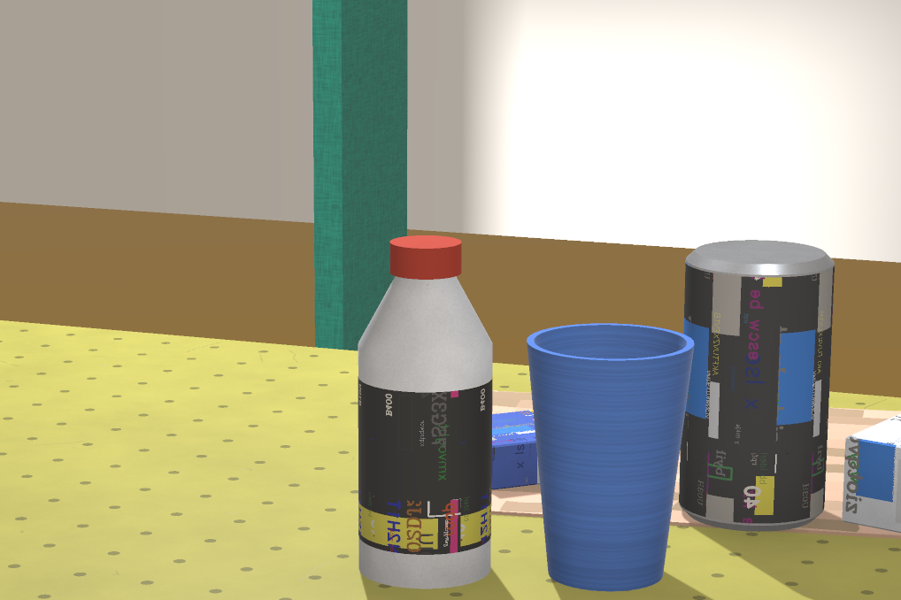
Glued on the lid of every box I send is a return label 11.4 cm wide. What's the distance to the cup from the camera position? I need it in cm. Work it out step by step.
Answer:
Real span ≈ 11.7 cm
Endpoints: (610, 324), (610, 590)
Span in pixels = 590 - 324 = 266 px
Focal length ≈ 2560 px
Depth = focal length * real span / span in pixels = 2560 * 11.7 / 266 = 112.6 cm
